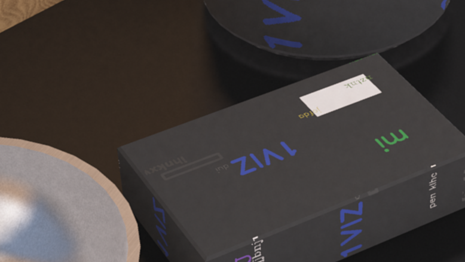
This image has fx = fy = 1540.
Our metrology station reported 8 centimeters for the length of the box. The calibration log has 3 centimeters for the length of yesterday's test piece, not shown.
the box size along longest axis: 8 centimeters
